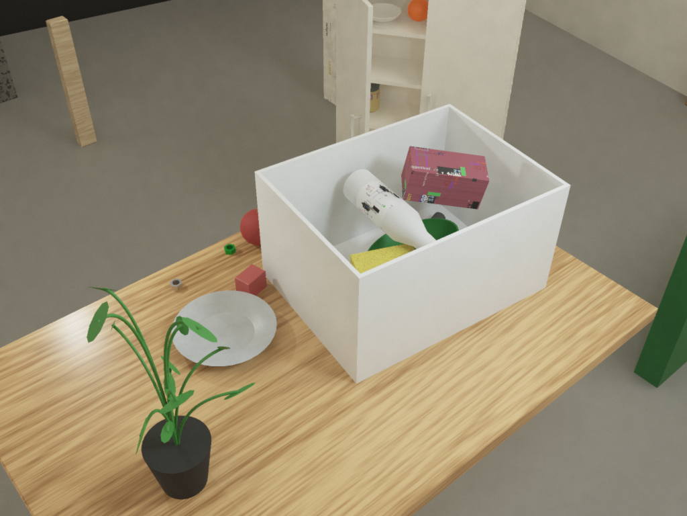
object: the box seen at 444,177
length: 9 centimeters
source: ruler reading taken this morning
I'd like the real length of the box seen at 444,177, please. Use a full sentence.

Along its longest axis, the box seen at 444,177 measures 9 centimeters.

